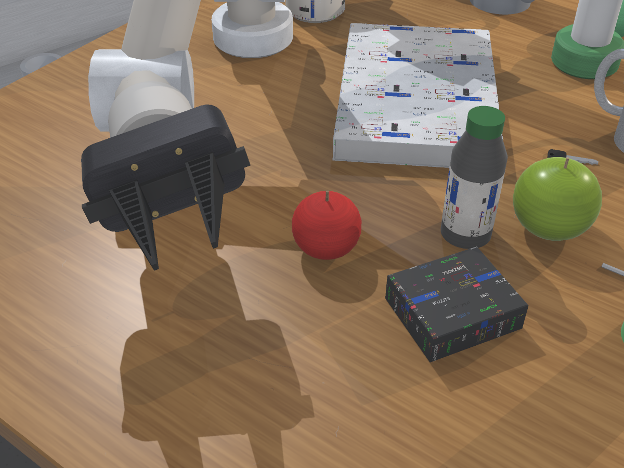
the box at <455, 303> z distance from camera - 24.2 in.
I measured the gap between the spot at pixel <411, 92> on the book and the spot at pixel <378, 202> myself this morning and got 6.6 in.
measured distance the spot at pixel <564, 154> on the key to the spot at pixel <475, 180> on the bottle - 8.2 in.
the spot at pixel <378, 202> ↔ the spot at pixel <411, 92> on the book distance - 6.6 in.
